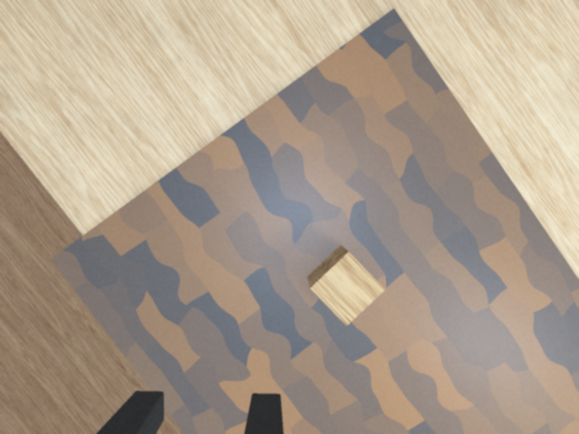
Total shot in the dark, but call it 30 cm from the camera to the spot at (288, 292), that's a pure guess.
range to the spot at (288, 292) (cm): 35.4
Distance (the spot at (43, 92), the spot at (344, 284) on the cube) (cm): 33.1
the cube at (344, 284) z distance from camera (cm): 30.8
